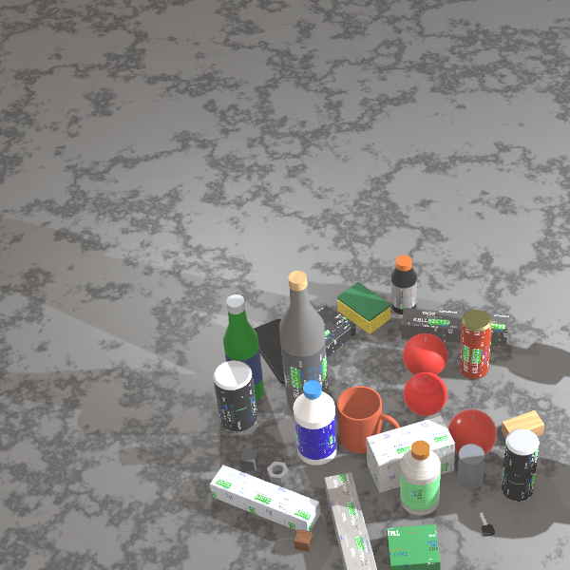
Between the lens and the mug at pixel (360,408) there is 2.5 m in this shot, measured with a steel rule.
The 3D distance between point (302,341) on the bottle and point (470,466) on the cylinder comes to 0.4 m.
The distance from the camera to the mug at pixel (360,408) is 2.5 m.
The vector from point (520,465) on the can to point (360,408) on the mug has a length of 0.4 m.
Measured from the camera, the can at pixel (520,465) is 2.3 m away.
